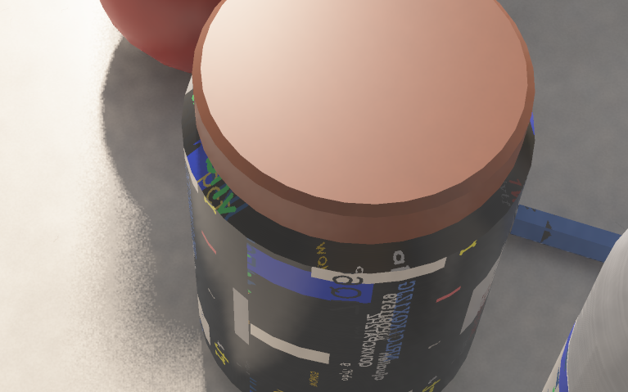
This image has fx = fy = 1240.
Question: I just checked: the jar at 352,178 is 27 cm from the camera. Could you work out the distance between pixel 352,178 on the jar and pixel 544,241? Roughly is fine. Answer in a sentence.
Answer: Pixel 352,178 on the jar and pixel 544,241 are 14 cm apart.

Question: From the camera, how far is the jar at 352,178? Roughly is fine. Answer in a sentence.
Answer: Relative to the camera, the jar at 352,178 sits at a depth of 27 cm.

